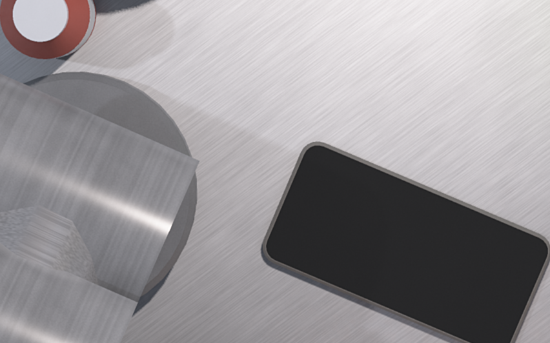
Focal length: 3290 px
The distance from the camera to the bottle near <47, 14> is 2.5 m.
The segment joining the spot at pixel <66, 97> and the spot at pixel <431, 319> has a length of 0.3 m.
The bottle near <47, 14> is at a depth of 2.5 m.
